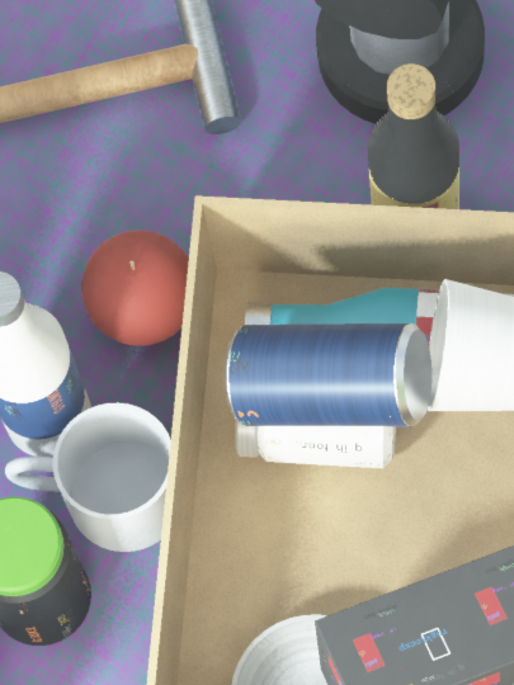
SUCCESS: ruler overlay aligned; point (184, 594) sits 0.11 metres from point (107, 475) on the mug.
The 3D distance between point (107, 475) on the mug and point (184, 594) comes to 0.11 metres.
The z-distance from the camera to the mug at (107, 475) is 2.05 metres.
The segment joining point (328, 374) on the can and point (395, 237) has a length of 0.15 metres.
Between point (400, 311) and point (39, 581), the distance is 0.34 metres.
